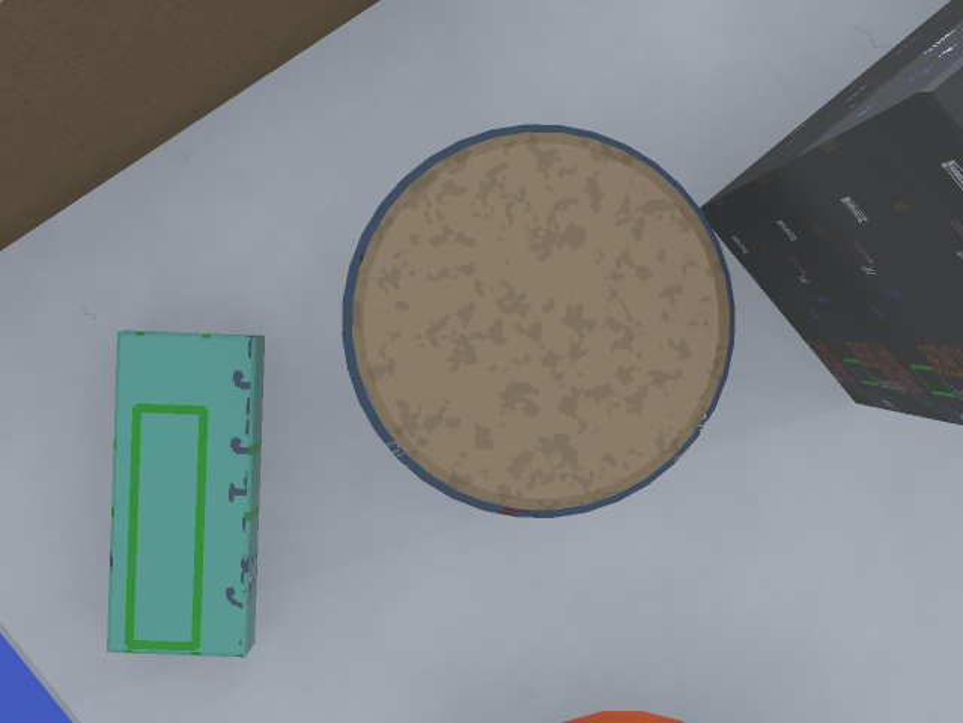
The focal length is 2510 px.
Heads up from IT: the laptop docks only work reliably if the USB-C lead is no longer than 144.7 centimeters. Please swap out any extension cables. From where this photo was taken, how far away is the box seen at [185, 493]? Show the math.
Real size ≈ 6.9 cm
Edge pixels: (180, 655), (191, 334)
Size in pixels = √((191 − 180)² + (655 − 334)²) = 321 px
Depth = focal length × real size ÷ size in pixels = 2510 × 6.9 ÷ 321 = 54.0 cm
